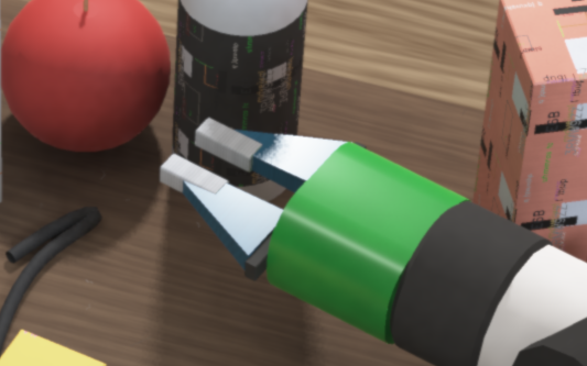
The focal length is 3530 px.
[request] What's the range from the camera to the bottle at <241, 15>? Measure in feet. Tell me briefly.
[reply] The scene depth at the bottle at <241, 15> is 5.3 ft.
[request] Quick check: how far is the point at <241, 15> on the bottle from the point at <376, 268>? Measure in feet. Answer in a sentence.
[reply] The vector from the point at <241, 15> on the bottle to the point at <376, 268> has a length of 0.6 ft.
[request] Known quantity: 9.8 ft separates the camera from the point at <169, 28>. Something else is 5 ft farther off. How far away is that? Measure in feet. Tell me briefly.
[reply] It works out to 14.8 ft.
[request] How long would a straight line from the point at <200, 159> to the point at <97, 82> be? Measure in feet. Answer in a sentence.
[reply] A string stretched from the point at <200, 159> to the point at <97, 82> would measure 0.2 ft.
